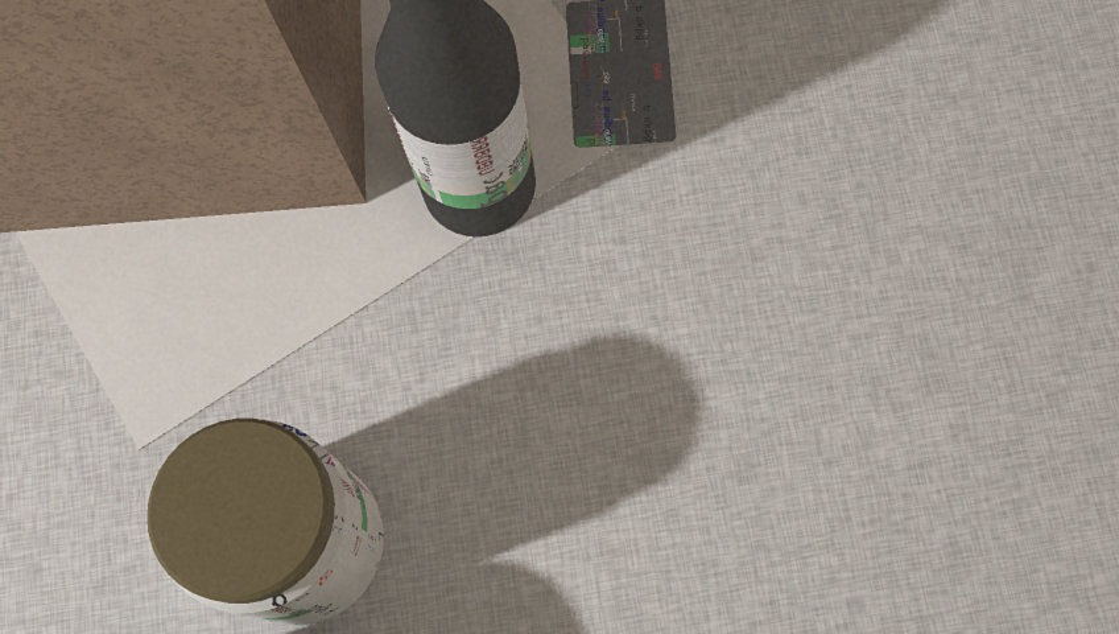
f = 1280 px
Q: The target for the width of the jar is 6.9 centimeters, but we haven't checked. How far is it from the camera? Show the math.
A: Actual size: about 7.8 cm
Edge pixels: (245, 614), (288, 425)
Apparent size = sqrt((288 - 245)^2 + (614 - 425)^2) = 194 px
Distance = focal length * actual size / apparent size = 1280 * 7.8 / 194 = 51.5 cm
